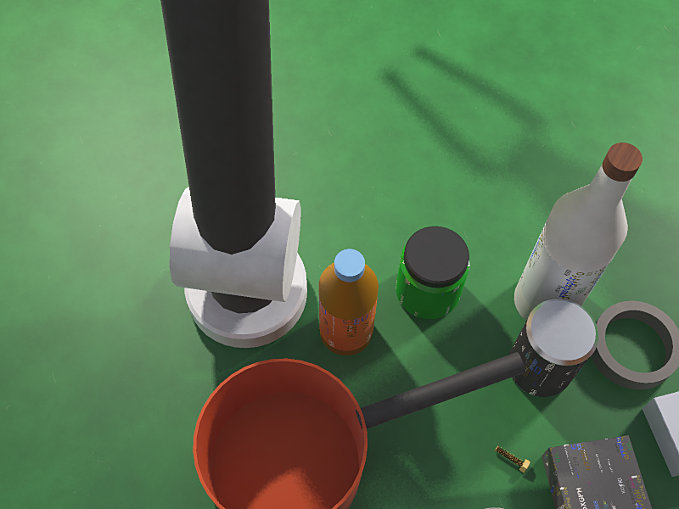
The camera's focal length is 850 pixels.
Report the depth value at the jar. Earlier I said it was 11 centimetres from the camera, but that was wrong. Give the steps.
True span ≈ 7.4 cm
Edges: (399, 267), (465, 278)
Span in the image = √((465 − 399)² + (278 − 267)²) = 67 px
Depth = focal length × true span ÷ span in the image = 850 × 7.4 ÷ 67 = 93.9 cm
